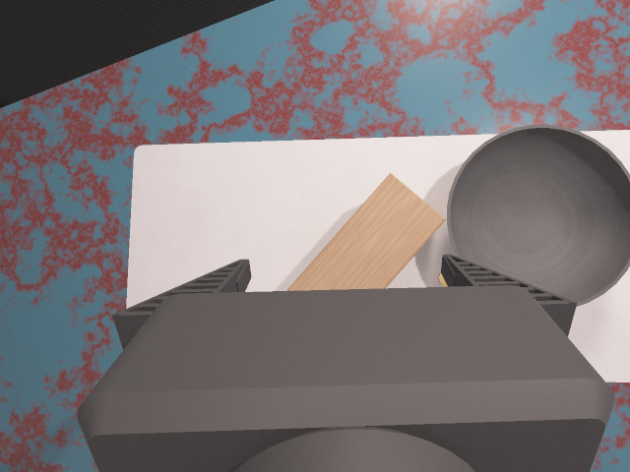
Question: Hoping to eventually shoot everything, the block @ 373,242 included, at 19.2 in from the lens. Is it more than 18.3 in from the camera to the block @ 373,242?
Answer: no

